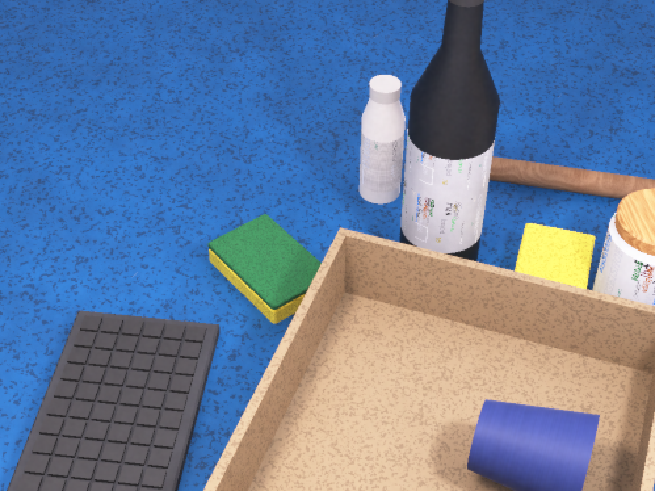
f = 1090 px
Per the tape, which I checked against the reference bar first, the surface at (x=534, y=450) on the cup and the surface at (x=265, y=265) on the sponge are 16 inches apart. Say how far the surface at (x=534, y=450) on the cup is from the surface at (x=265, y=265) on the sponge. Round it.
16 inches
